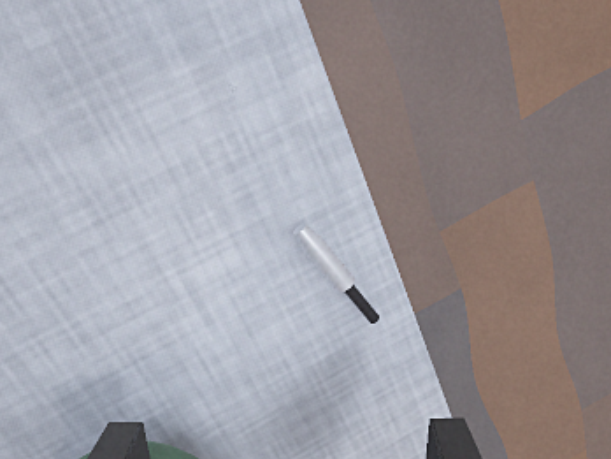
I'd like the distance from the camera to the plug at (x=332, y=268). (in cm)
18cm
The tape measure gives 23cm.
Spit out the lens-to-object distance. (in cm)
23cm
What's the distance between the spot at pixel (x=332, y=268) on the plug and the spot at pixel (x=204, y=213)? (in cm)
5cm
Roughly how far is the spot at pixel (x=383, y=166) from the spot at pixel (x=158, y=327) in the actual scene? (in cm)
11cm
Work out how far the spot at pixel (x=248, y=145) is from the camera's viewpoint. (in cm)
22cm
